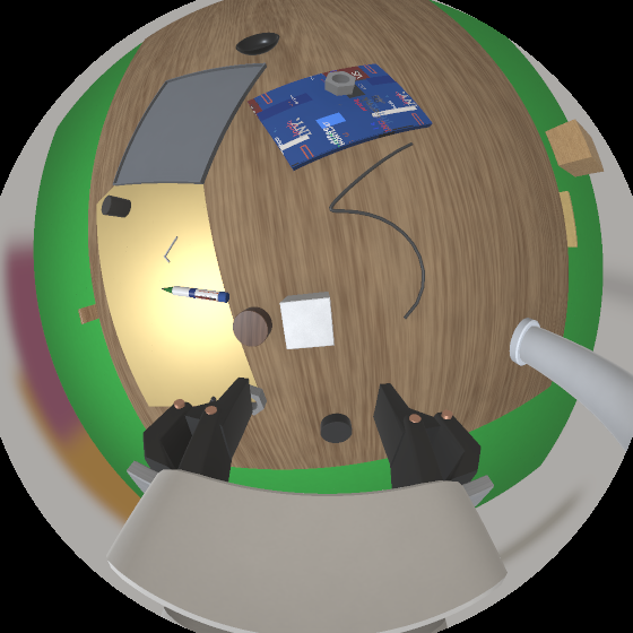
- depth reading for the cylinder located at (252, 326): 0.24 meters
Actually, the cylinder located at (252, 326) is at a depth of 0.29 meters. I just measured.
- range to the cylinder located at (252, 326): 0.29 meters
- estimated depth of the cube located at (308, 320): 0.25 meters
